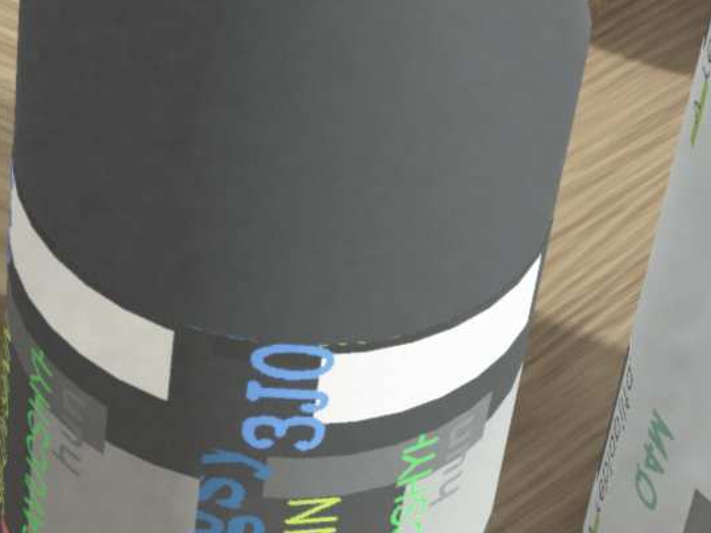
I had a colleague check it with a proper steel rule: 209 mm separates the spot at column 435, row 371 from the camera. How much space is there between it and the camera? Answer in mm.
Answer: The spot at column 435, row 371 is at a depth of 209 mm.
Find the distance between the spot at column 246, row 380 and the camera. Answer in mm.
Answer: In camera coordinates, the spot at column 246, row 380 has a depth of 205 mm.
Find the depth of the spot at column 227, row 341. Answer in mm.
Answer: The spot at column 227, row 341 sits 202 mm from the camera.
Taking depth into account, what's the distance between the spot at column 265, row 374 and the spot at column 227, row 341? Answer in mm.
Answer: From the spot at column 265, row 374 to the spot at column 227, row 341 it is 4 mm.
